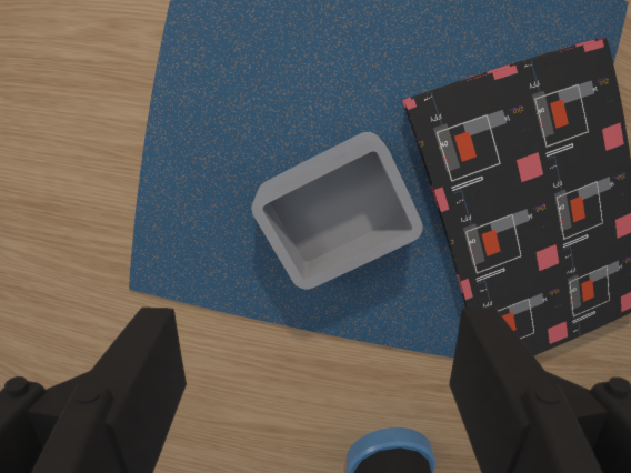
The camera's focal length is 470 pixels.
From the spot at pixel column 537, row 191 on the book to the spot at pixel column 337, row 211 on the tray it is 15.2cm.
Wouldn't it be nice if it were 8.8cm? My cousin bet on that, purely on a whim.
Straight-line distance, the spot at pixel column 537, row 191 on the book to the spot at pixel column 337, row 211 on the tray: 15.2cm.
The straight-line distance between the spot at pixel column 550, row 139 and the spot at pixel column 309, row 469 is 38.5cm.
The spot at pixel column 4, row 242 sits 35.4cm from the camera.
